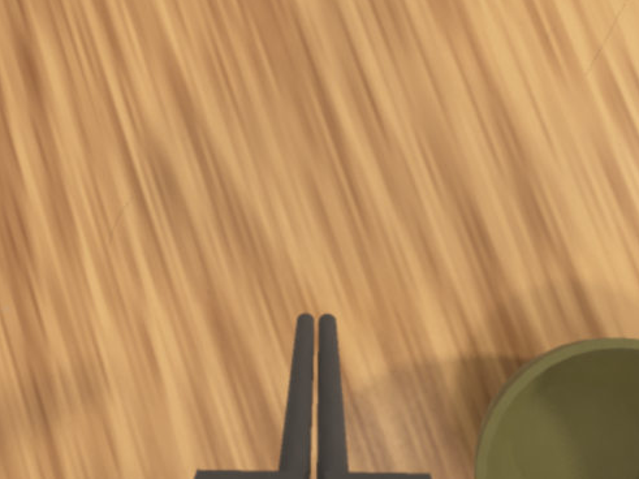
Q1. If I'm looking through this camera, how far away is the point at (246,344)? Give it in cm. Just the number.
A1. 18.4

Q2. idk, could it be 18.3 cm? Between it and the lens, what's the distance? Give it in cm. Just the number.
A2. 18.4

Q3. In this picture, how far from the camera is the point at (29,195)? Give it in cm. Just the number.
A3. 19.5

